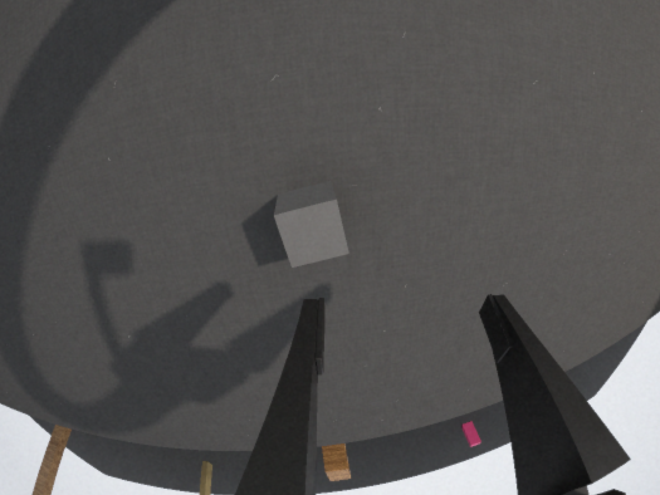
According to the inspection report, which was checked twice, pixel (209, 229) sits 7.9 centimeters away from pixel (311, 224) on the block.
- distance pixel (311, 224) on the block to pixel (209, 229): 7.9 centimeters
